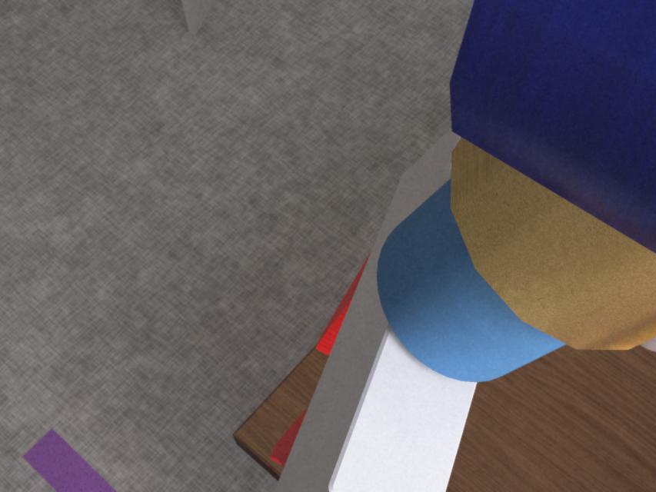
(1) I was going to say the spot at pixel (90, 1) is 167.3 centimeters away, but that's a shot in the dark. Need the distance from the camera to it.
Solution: 205.7 centimeters
